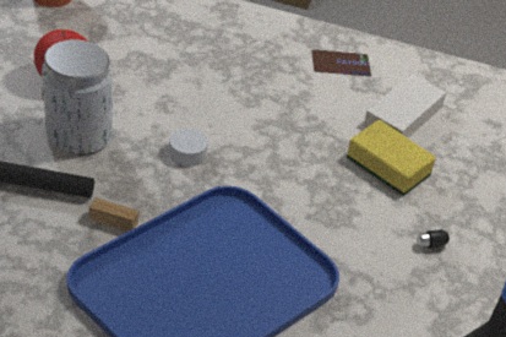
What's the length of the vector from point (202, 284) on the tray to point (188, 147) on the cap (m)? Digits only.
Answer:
0.22
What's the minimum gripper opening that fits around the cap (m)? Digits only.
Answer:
0.05
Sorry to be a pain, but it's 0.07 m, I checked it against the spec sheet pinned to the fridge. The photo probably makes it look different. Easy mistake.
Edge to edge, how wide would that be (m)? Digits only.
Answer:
0.07
